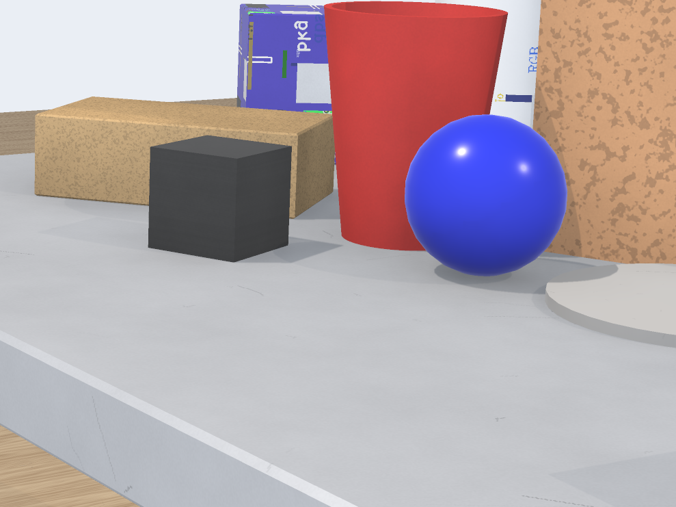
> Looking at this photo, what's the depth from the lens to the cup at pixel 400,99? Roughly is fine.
Estimated at 65 centimeters.
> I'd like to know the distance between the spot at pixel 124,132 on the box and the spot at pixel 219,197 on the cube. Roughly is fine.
Around 11 centimeters.
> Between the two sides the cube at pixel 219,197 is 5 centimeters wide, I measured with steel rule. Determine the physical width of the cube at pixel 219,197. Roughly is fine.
The answer is 5 centimeters.
